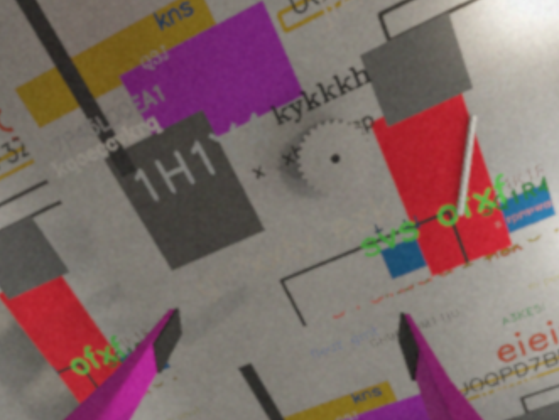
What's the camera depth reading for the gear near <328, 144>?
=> Estimated at 226 mm.
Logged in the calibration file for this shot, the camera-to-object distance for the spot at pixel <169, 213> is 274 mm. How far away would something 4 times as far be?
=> That comes to 1096 mm.
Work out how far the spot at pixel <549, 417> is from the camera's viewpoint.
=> That's 301 mm.
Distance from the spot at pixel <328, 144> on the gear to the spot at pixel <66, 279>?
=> 244 mm
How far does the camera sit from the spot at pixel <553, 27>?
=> 210 mm from the camera.
